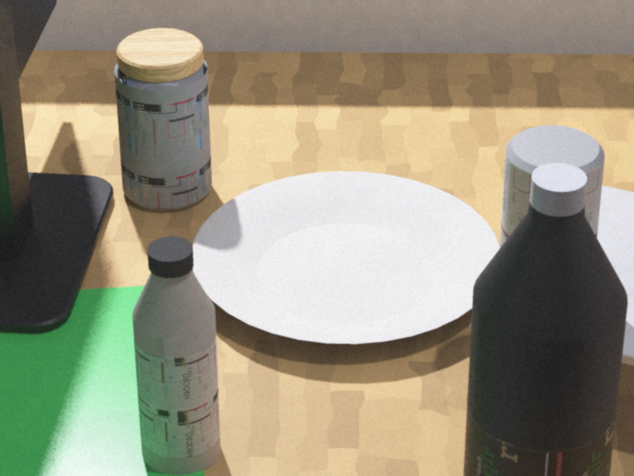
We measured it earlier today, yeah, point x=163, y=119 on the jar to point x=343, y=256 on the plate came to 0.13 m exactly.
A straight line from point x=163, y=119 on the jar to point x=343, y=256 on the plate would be 0.13 m long.
